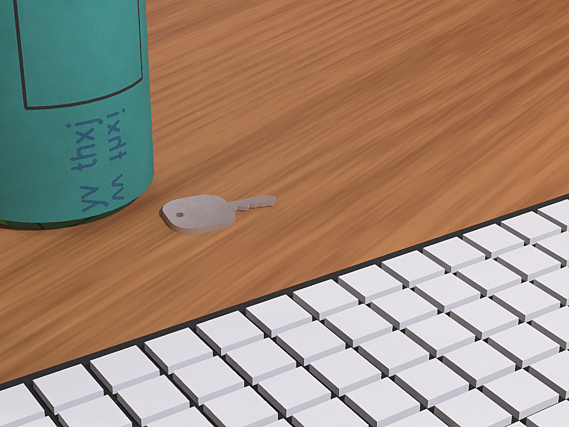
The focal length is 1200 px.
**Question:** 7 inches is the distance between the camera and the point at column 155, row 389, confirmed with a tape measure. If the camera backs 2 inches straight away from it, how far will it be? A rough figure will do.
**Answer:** 9 inches

